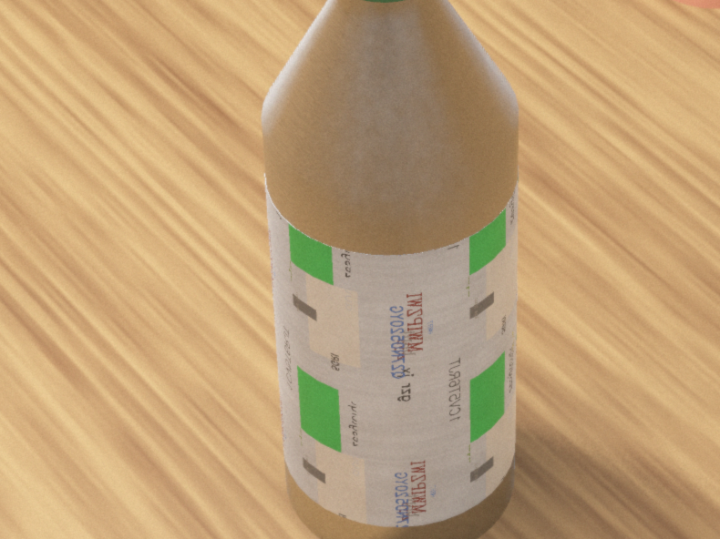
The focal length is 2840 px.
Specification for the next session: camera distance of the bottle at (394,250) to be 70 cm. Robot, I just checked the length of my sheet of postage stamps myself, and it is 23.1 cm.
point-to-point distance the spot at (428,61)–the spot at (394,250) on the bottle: 5.2 cm.
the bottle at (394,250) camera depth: 74.2 cm.
